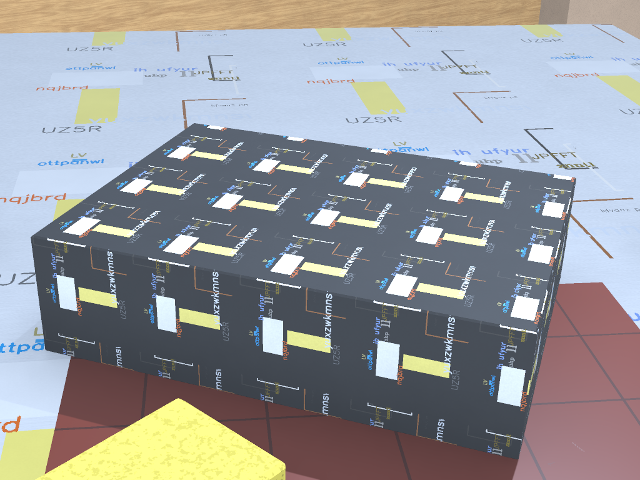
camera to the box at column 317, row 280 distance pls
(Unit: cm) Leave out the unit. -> 38.2
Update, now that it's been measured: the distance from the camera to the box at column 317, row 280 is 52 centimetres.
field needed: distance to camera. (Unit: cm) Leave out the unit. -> 52
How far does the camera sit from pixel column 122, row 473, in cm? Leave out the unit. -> 42.5
